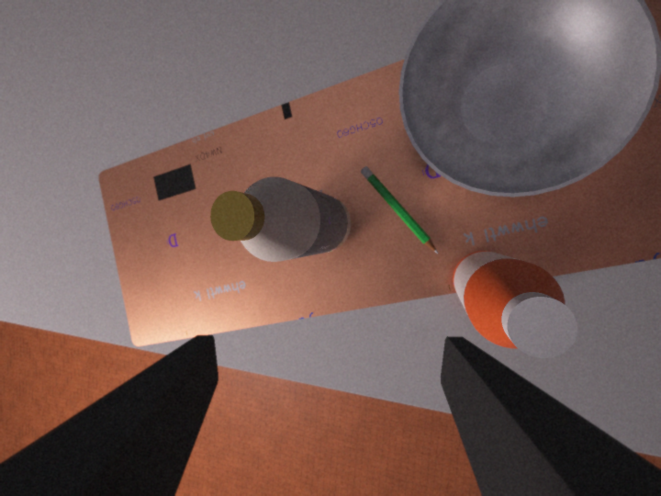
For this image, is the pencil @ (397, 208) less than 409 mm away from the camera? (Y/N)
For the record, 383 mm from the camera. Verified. Y
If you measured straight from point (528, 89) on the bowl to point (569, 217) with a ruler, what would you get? approx. 138 mm
